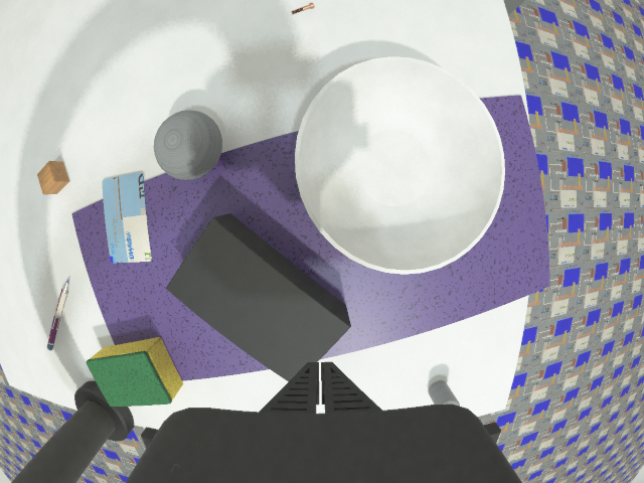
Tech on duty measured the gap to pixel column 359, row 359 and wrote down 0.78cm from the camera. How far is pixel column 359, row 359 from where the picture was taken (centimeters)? About 28.2cm, going by the photo. Is 0.78cm a typo?
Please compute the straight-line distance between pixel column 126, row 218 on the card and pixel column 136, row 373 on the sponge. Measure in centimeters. 15.3cm
